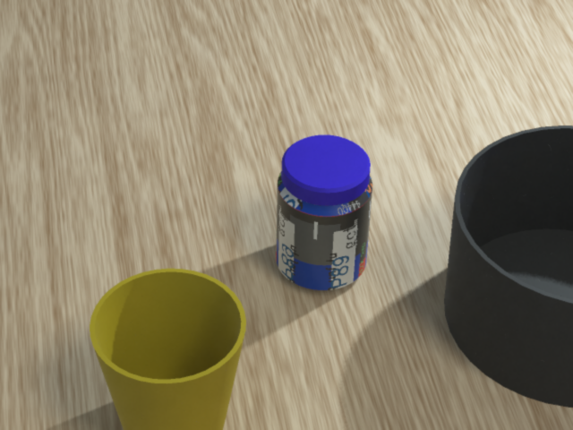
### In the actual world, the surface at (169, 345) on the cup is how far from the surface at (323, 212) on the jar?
Looks like 0.131 m.

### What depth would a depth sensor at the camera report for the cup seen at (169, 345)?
The depth is 0.839 m.

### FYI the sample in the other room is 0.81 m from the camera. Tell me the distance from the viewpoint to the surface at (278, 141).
Its depth is about 1.038 m.

